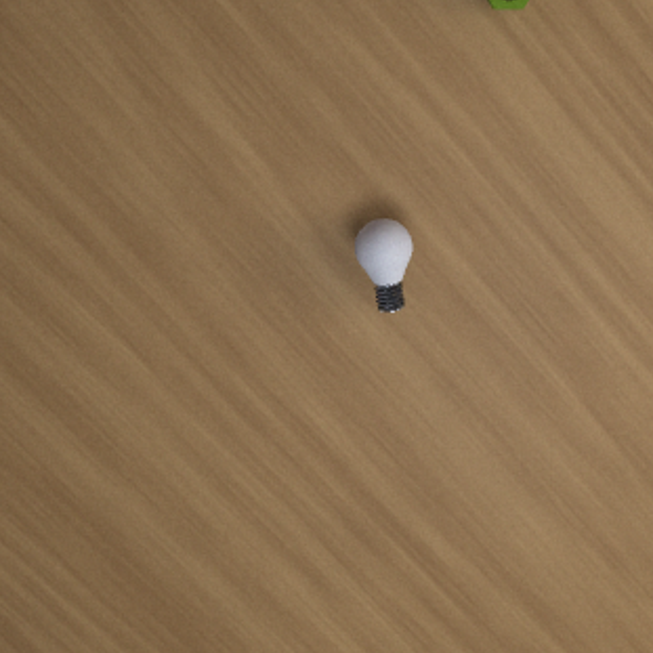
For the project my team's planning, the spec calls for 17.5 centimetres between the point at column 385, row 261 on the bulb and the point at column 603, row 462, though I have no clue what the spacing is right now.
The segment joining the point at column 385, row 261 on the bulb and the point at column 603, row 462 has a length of 14.2 centimetres.
